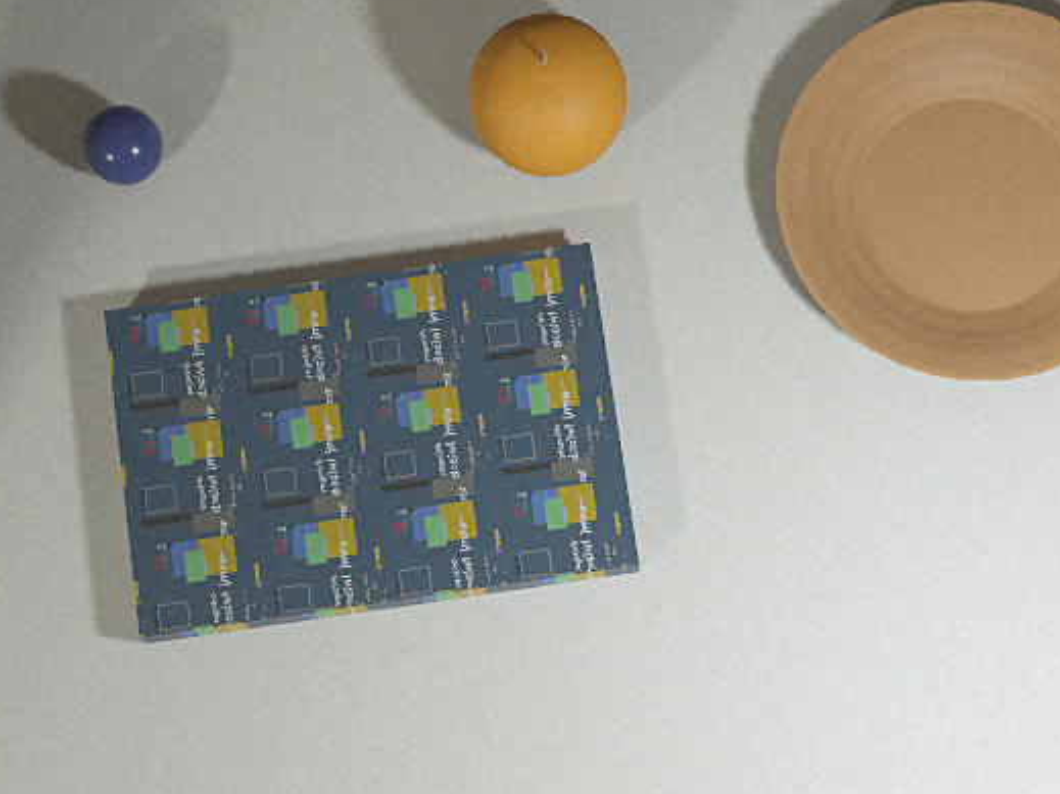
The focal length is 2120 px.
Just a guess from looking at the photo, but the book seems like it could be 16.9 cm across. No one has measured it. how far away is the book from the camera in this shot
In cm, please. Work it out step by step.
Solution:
Physical size ≈ 16.9 cm
Endpoints: (343, 278), (390, 608)
Apparent size = √((390 - 343)² + (608 - 278)²) = 333 px
Distance from the camera = focal length · physical size / apparent size = 2120 · 16.9 / 333 = 107.6 cm
